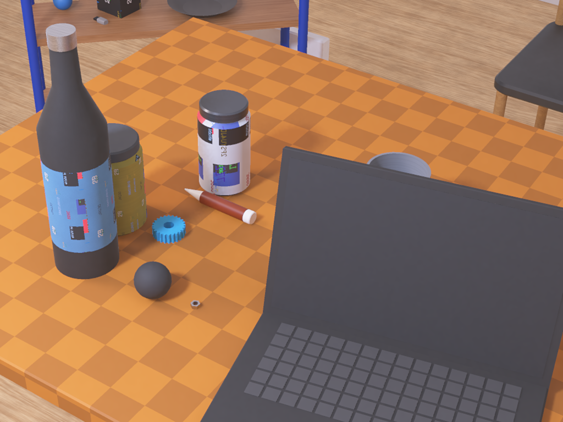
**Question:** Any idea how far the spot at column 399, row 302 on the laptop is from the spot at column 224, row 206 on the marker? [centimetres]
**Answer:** 30.6

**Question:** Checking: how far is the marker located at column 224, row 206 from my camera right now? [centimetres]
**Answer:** 129.8

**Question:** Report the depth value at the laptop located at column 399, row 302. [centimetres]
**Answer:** 108.7

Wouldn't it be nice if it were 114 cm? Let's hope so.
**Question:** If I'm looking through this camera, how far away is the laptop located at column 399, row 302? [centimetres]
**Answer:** 108.7

